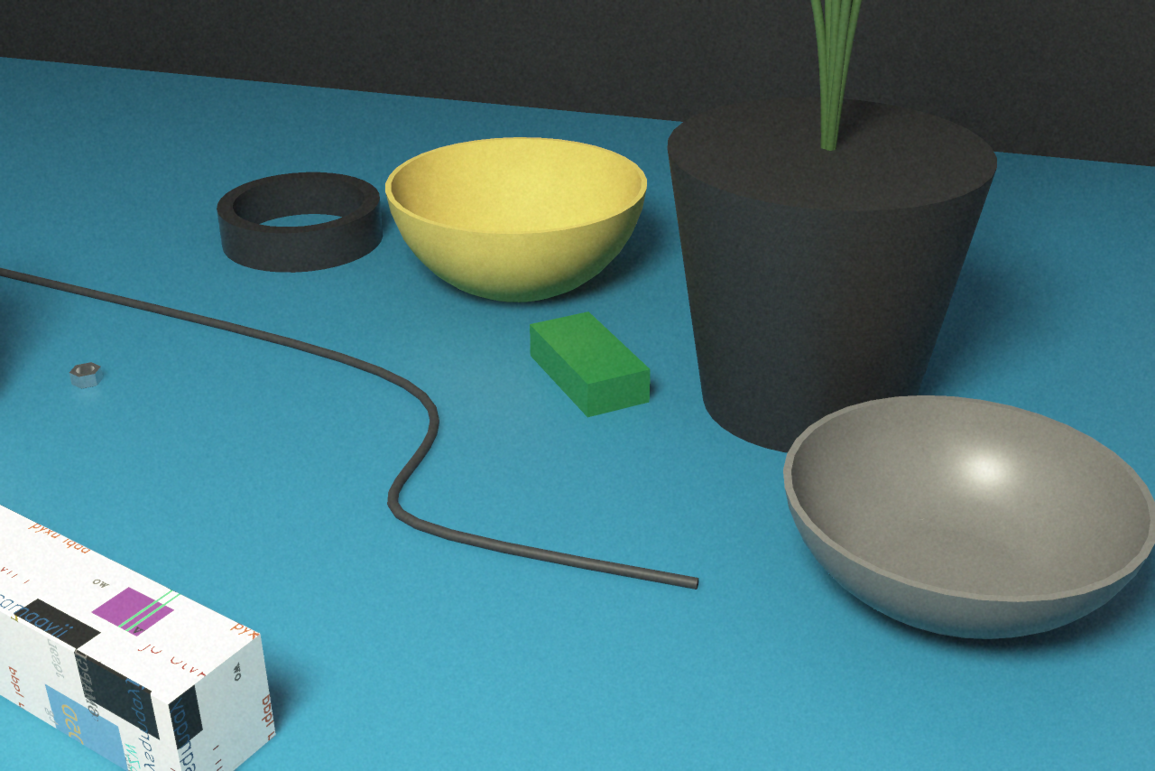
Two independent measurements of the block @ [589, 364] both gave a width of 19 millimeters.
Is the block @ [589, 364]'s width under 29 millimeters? Yes.
